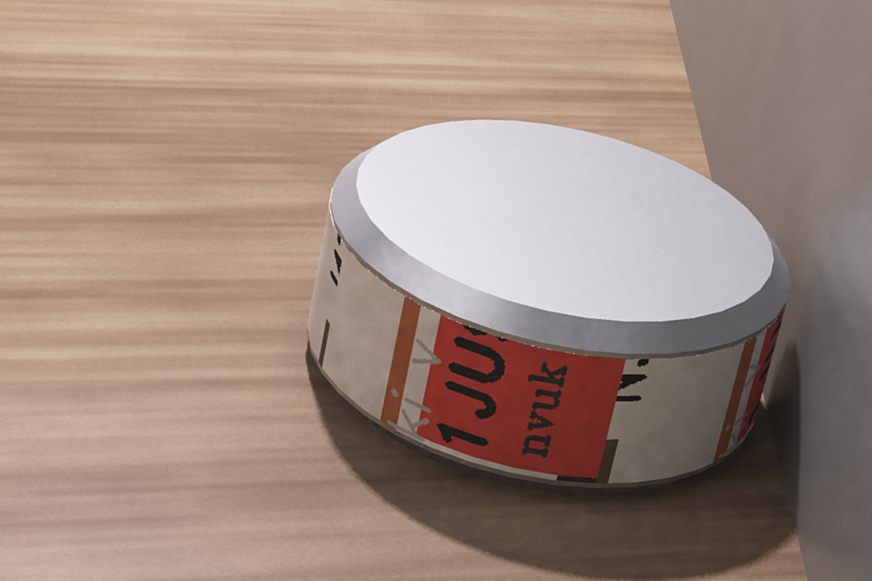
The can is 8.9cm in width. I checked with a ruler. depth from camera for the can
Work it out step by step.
Actual size = 8.9 cm, as given
Edge pixels: (318, 266), (773, 349)
Size in pixels = √((773 - 318)² + (349 - 266)²) = 463 px
Focal length ≈ 2660 px
Depth = focal length × actual size / size in pixels = 2660 × 8.9 / 463 = 51.1 cm
